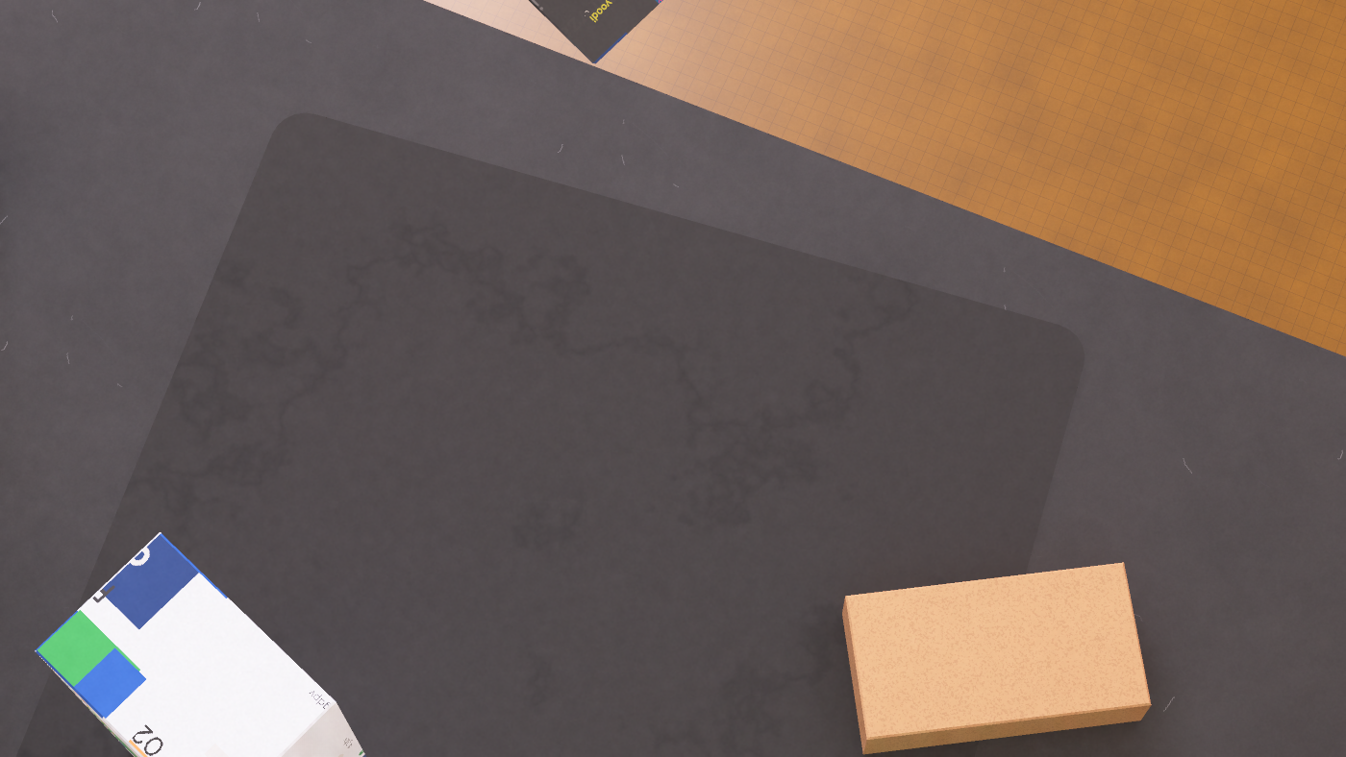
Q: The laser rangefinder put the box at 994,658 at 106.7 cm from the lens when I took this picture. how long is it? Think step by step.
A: Depth ≈ 106.7 cm (your figure)
Edge pixels: (852, 675), (1139, 640)
Span in pixels = √((1139 - 852)² + (675 - 640)²) = 289 px
Focal length ≈ 2590 px
Real span = depth × span in pixels / focal length = 106.7 × 289 / 2590 = 11.9 cm
